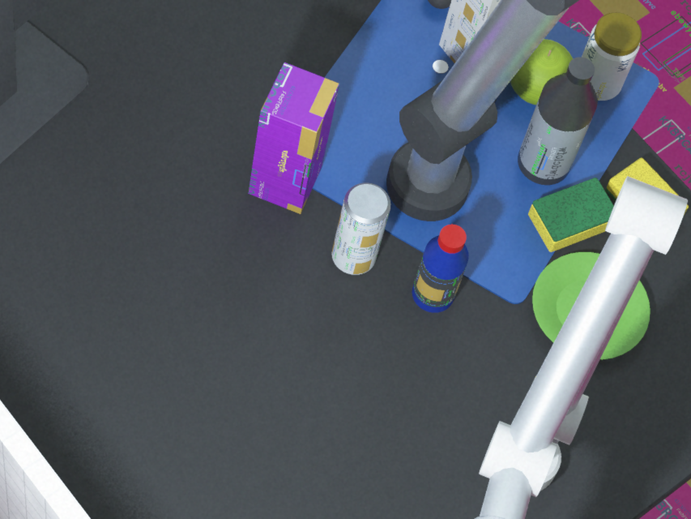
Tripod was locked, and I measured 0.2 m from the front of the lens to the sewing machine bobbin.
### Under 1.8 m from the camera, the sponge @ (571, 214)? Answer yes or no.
no

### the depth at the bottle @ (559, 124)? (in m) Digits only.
2.33

